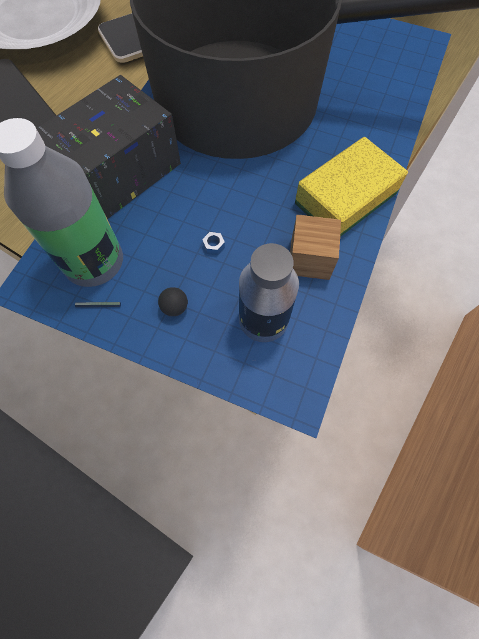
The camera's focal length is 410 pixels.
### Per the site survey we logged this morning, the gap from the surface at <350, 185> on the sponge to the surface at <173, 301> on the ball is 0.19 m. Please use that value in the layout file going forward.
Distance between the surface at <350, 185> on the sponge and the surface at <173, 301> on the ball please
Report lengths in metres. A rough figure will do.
0.19

